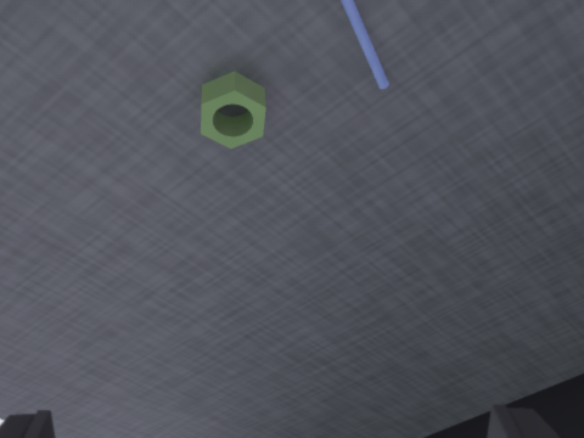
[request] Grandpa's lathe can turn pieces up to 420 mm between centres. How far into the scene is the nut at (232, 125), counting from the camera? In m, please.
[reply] 0.35
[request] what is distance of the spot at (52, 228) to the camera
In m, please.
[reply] 0.407
